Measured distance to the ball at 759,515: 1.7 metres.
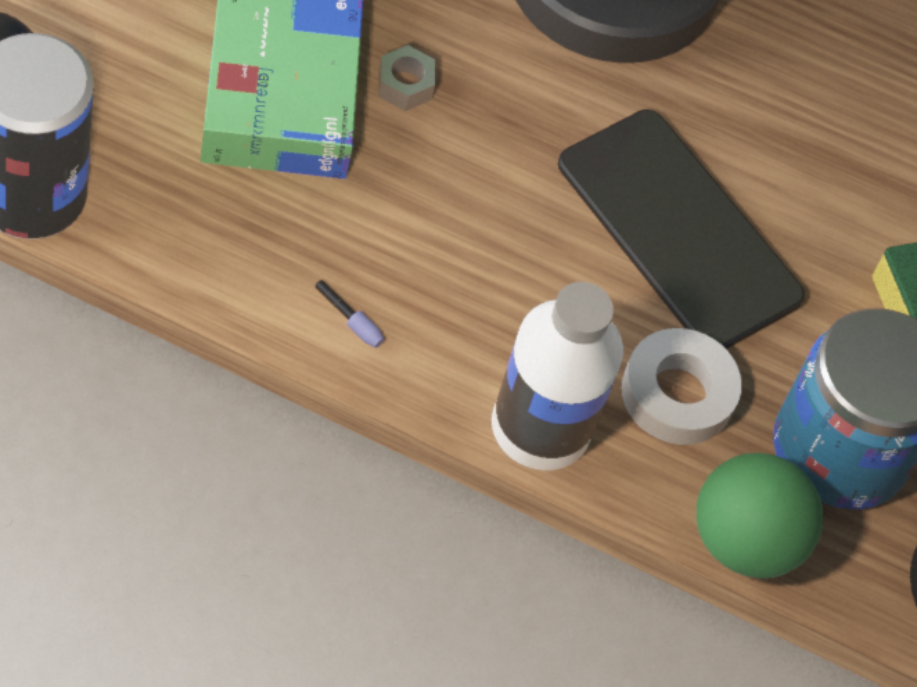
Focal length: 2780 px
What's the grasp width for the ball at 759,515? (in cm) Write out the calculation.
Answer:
Distance ~ 170.0 cm (as stated)
Edges: (696, 515), (822, 515)
Size in pixels = 822 - 696 = 126 px
True size = distance * size in pixels / focal length = 170.0 * 126 / 2780 = 7.7 cm
